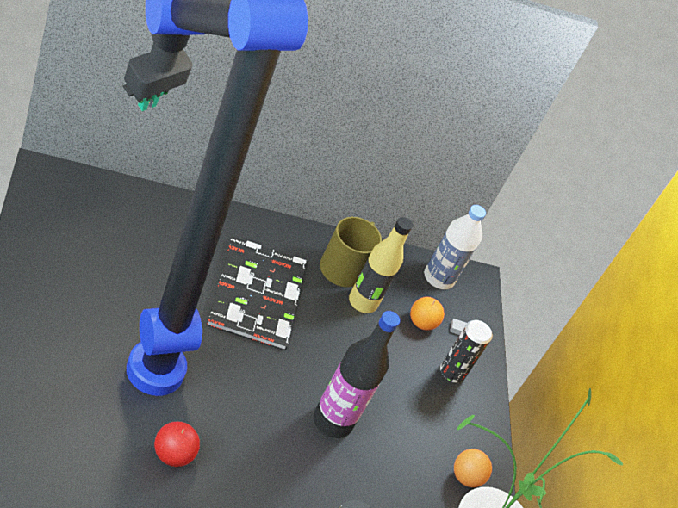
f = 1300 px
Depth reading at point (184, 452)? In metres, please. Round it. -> Roughly 2.1 meters from the viewpoint.
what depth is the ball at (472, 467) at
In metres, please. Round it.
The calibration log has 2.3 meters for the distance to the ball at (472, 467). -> Depth: 2.3 meters.
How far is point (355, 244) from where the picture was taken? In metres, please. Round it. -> The camera is 2.6 meters from point (355, 244).
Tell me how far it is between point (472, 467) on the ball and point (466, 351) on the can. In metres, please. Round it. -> It comes to 0.2 meters.
